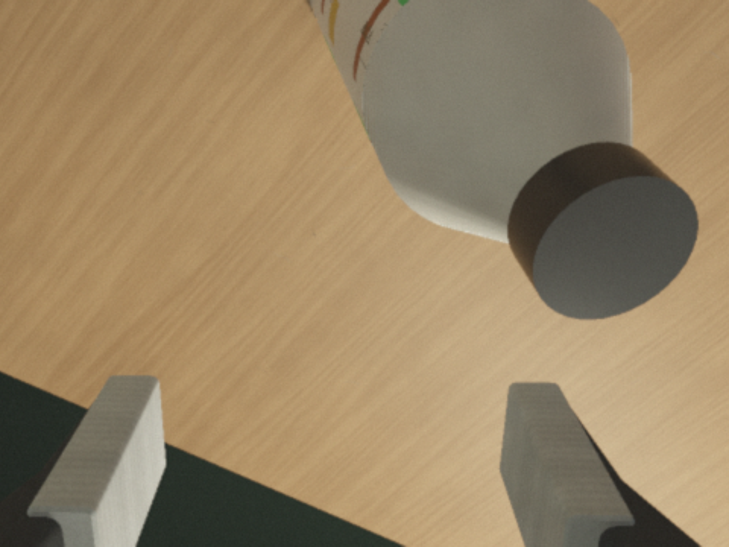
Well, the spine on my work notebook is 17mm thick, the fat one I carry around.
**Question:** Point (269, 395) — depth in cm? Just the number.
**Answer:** 39.1

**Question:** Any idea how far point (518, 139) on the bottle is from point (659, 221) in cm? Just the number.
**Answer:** 3

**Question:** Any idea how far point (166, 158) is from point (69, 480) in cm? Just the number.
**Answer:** 22.7

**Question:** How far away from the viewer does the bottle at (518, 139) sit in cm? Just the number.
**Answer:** 14

